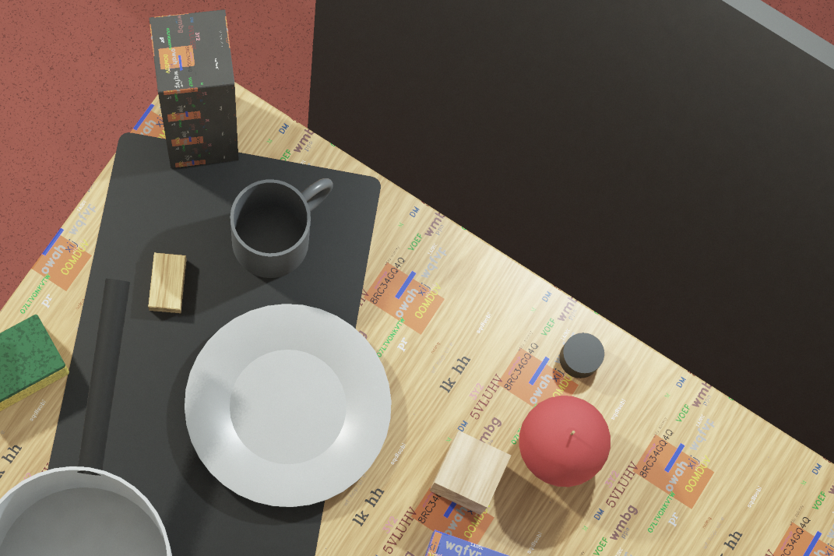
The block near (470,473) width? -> Approximately 0.05 meters.
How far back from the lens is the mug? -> Approximately 1.7 meters.
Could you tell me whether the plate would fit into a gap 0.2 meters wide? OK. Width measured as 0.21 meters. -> Nope.
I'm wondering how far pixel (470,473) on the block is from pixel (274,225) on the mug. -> Approximately 0.34 meters.
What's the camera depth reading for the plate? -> Approximately 1.82 meters.
